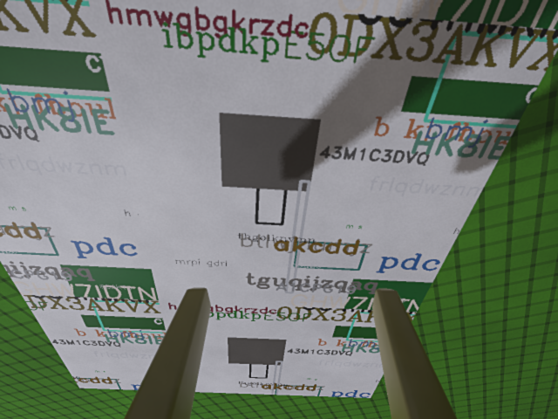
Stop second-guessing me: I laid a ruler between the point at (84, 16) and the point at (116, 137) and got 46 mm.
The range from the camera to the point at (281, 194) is 172 mm.
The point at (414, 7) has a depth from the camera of 121 mm.
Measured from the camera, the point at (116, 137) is 153 mm away.
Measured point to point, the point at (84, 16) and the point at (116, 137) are 46 mm apart.
